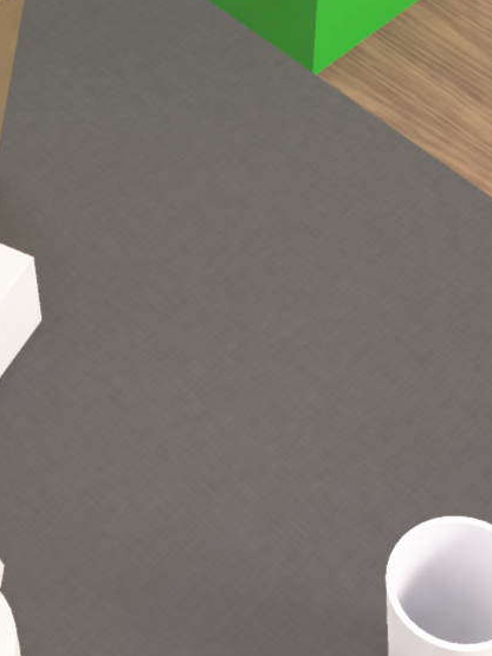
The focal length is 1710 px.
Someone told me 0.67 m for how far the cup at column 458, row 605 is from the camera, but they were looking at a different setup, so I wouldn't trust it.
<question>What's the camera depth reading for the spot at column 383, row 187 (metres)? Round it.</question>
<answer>1.04</answer>
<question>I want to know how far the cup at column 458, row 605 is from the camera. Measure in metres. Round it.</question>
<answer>0.83</answer>
